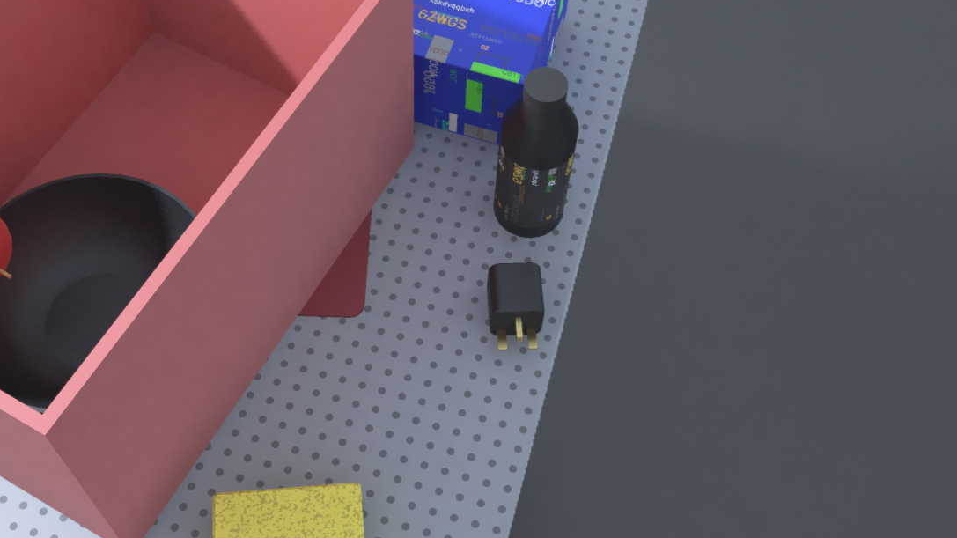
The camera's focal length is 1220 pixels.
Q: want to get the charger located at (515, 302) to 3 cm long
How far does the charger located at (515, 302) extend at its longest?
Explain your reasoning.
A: Distance from the camera ≈ 87.5 cm
Opposite edges: (514, 263), (517, 341)
Size in pixels = sqrt((517 - 514)^2 + (341 - 263)^2) = 78 px
Actual size = distance from the camera * size in pixels / focal length = 87.5 * 78 / 1220 = 5.6 cm
